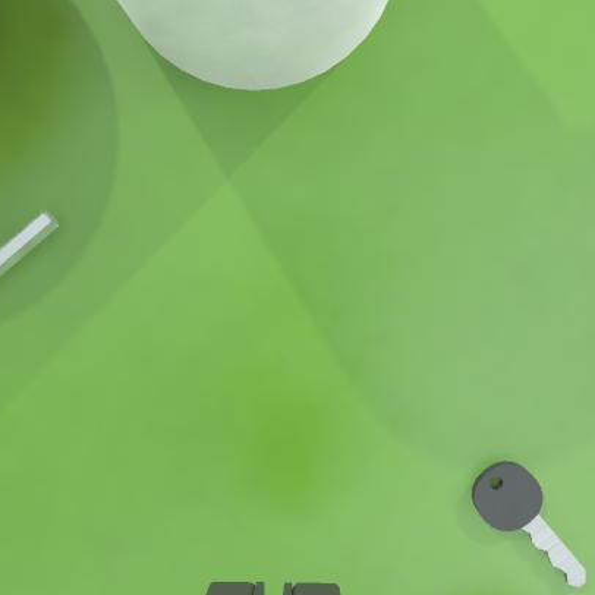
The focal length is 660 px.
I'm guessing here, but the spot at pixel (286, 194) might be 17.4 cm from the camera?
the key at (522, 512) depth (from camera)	19.1 cm.
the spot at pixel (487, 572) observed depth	19.5 cm.
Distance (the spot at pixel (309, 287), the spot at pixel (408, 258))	3 cm.
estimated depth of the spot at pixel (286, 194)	19.3 cm.
